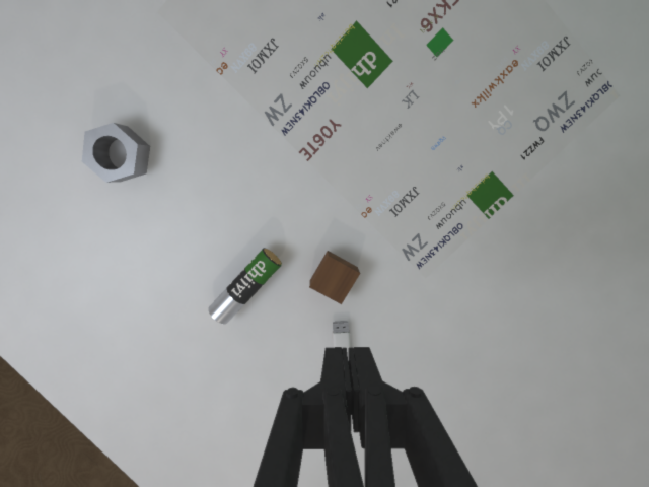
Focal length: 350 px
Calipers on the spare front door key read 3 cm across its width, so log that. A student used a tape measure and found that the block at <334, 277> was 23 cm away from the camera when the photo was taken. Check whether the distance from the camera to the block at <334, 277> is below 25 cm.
yes
